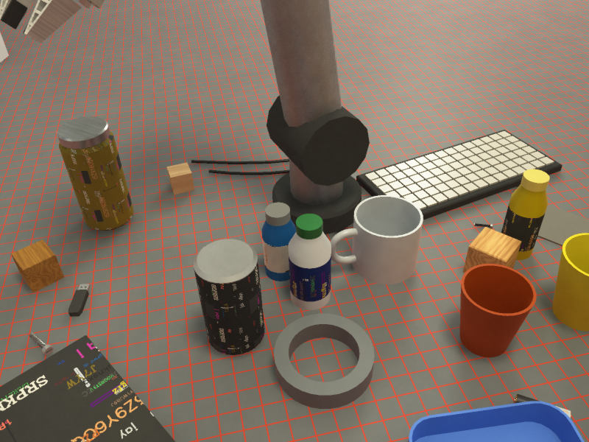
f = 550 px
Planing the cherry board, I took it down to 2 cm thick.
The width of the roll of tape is 10 cm.
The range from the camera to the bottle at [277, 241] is 66 cm.
